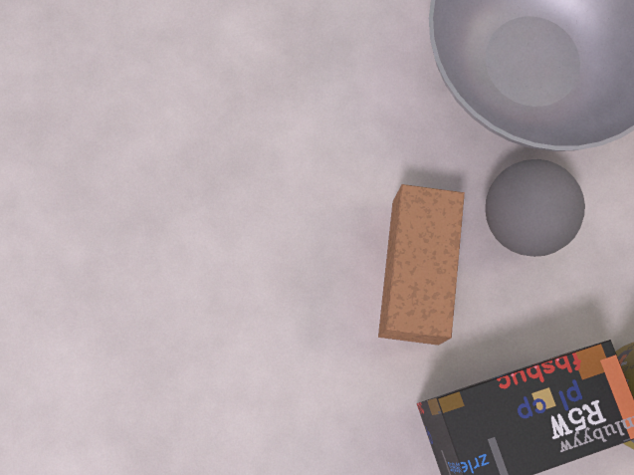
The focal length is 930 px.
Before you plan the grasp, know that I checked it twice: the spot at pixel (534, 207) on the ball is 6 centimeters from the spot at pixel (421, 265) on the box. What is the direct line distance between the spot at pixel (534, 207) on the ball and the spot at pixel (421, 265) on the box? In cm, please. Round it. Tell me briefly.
I get 6 centimeters.
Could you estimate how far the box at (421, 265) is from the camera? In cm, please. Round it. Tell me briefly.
The depth is 44 centimeters.
